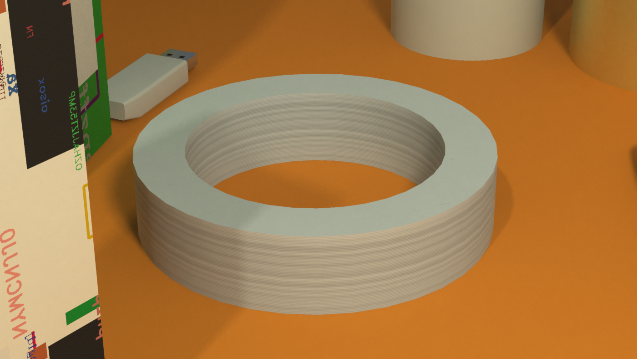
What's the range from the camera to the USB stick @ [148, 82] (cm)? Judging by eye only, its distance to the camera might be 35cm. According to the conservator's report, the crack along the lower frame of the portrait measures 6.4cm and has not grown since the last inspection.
47.5
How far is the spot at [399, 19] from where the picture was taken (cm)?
52.6
